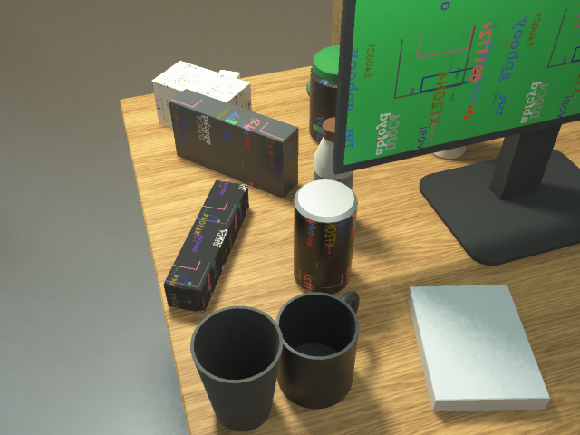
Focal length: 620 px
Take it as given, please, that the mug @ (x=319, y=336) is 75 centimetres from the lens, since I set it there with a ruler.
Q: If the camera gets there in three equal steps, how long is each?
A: 25 centimetres
